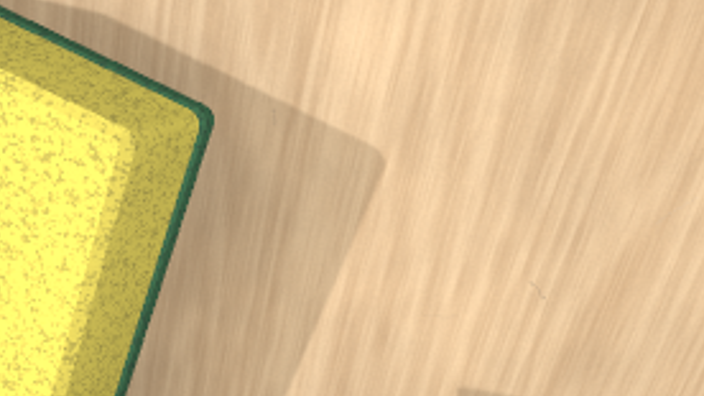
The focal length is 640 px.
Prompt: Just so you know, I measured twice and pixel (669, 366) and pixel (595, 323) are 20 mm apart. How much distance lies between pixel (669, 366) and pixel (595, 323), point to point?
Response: It's 20 mm, as stated.

